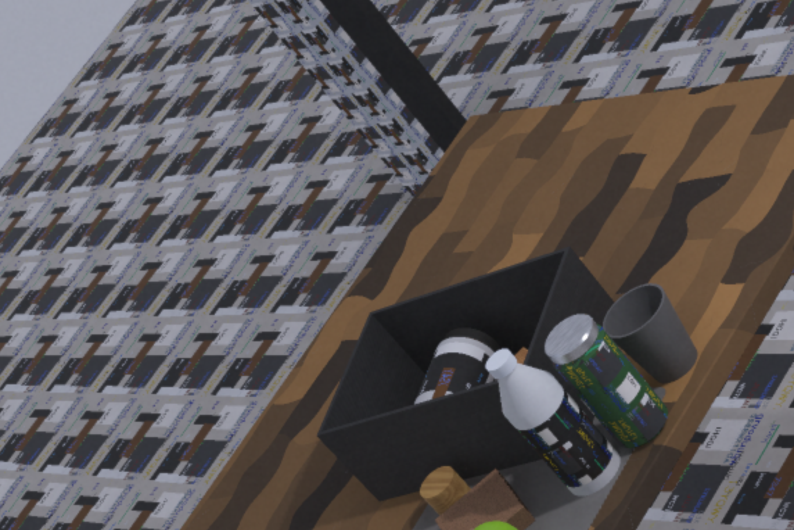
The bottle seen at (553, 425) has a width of 0.06 m.
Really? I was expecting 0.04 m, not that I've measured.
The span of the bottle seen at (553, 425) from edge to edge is 0.06 m.
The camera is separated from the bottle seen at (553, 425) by 2.29 m.
